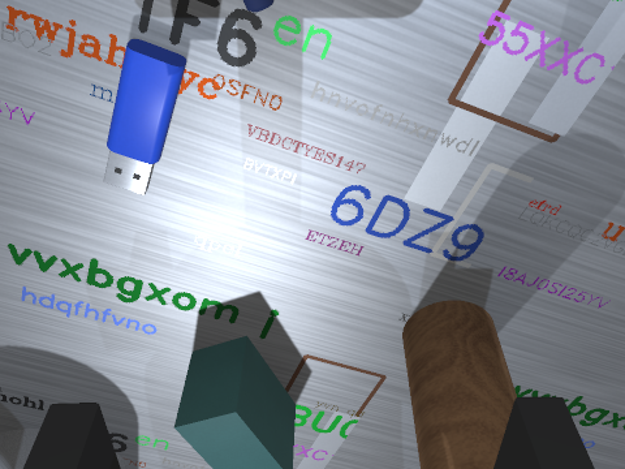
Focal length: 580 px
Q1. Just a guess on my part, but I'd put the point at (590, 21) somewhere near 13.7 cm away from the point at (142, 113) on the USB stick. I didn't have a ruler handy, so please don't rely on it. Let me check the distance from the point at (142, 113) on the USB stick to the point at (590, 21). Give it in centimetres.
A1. 11.4 cm

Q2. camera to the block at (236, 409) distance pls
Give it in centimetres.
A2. 18.7 cm

